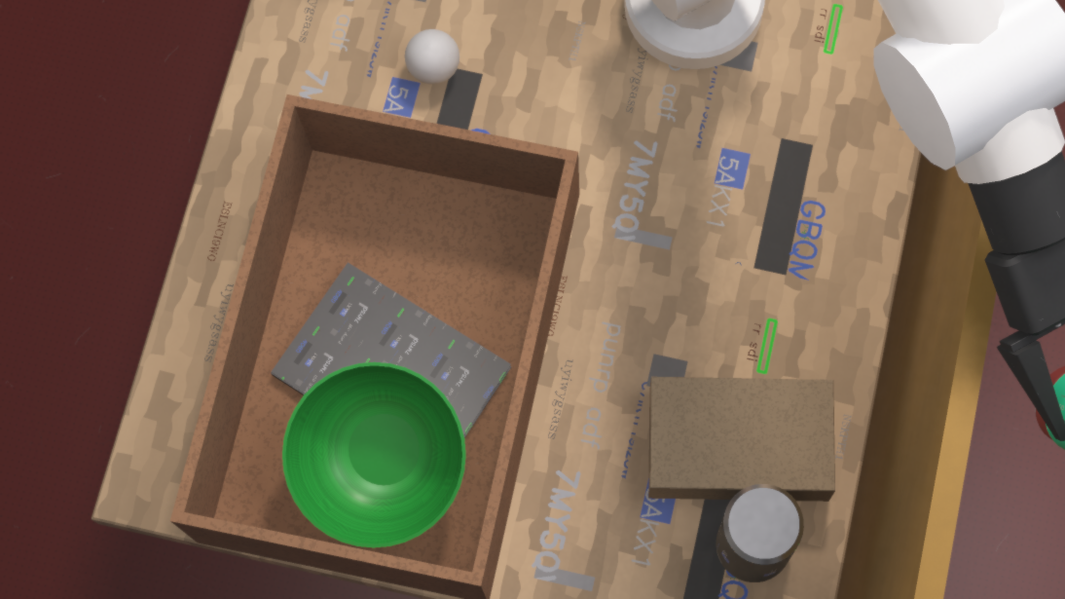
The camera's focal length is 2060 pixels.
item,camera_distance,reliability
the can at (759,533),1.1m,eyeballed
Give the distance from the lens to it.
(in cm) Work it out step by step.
True size ~ 6.3 cm
Edges: (722, 520), (796, 546)
Size in the image = sqrt((796 - 722)**2 + (546 - 520)**2) = 78 px
Depth = focal length * true size / size in the image = 2060 * 6.3 / 78 = 166.4 cm
